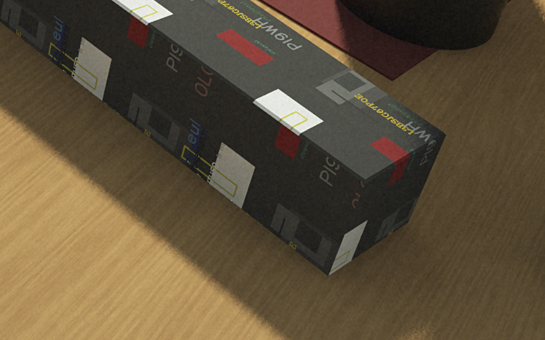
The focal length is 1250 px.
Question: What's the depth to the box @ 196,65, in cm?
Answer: 39.6cm from the camera.

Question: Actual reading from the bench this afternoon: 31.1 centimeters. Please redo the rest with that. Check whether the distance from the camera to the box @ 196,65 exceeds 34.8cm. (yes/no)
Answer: No.

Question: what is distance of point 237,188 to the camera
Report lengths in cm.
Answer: 31.7cm.

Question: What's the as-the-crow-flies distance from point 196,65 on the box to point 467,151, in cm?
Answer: 9.7cm

